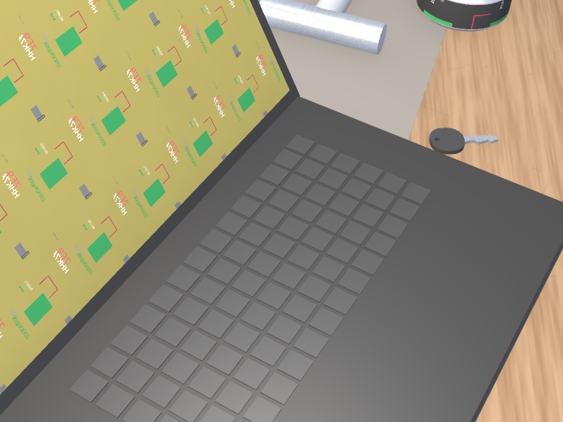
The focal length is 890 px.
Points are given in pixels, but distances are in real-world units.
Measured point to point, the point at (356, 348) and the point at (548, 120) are 28.7 cm apart.
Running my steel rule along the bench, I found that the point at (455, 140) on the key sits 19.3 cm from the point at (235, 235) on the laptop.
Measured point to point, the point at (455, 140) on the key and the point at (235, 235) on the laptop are 19.3 cm apart.
